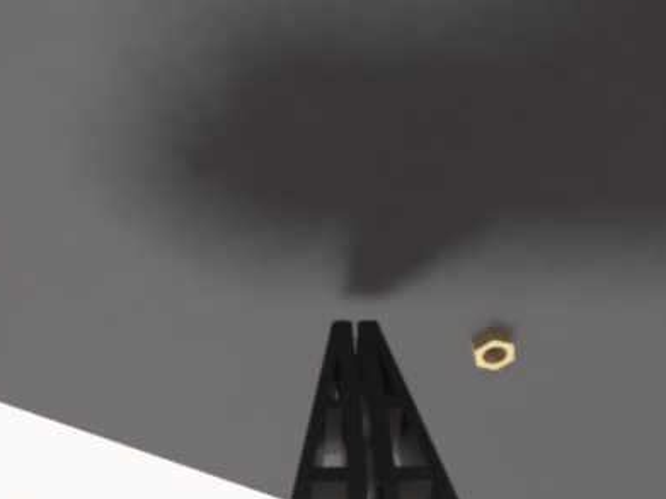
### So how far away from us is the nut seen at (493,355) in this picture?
149 millimeters

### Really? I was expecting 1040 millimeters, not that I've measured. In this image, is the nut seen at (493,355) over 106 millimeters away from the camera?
Yes

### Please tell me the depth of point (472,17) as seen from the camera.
97 millimeters

